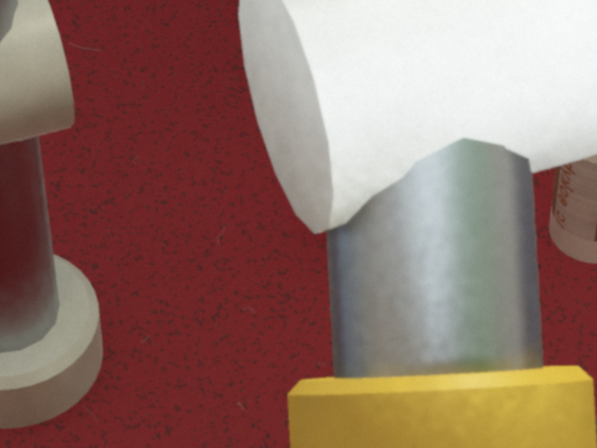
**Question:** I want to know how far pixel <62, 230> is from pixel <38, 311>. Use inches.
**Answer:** 4.3 in.

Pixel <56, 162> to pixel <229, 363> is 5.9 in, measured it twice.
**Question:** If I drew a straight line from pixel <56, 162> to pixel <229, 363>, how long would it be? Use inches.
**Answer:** 5.9 in.

